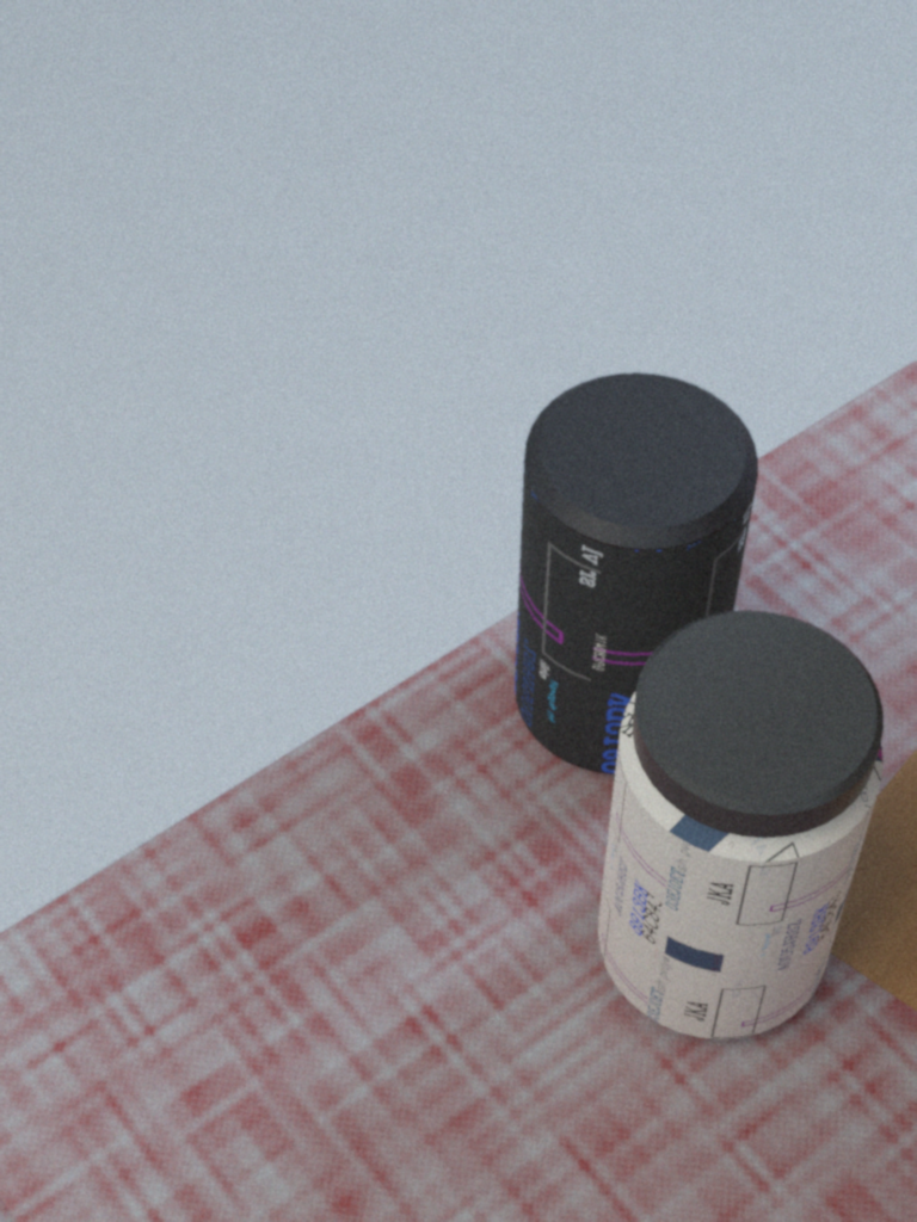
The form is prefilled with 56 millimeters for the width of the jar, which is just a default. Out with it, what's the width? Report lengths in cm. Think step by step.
Distance ≈ 55.5 cm
Endpoints: (614, 787), (857, 860)
Size in the image = sqrt((857 - 614)^2 + (860 - 787)^2) = 254 px
Focal length ≈ 2110 px
Physical size = distance * size in the image / focal length = 55.5 * 254 / 2110 = 6.7 cm
